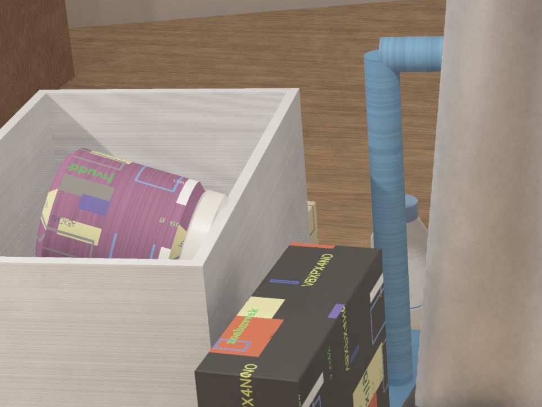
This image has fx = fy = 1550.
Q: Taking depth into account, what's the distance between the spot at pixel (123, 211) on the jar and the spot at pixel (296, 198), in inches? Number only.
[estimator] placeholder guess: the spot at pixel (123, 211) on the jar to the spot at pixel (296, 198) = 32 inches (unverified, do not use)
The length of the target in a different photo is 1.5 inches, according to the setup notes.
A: 9
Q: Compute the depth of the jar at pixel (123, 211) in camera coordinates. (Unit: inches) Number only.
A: 36
